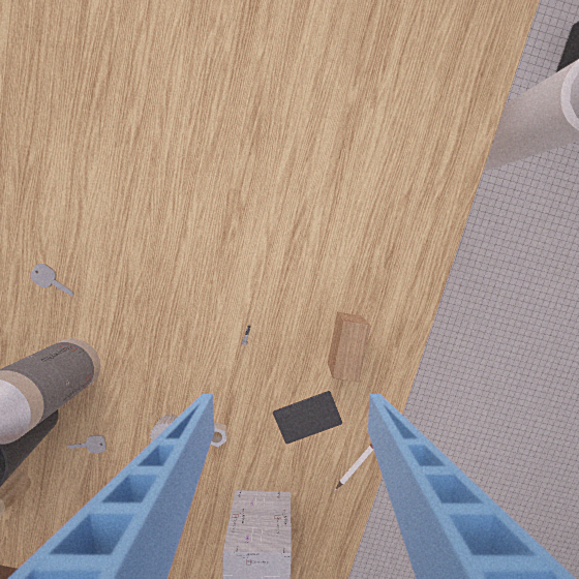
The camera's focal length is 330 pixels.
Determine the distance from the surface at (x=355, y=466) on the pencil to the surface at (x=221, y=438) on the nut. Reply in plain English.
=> approx 191mm
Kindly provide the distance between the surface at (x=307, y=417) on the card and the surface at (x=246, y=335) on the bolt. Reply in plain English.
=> My estimate is 145mm.
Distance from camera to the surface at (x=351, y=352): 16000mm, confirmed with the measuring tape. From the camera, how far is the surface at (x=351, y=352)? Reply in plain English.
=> Roughly 389mm. The 16000mm figure must have the wrong number or unit.
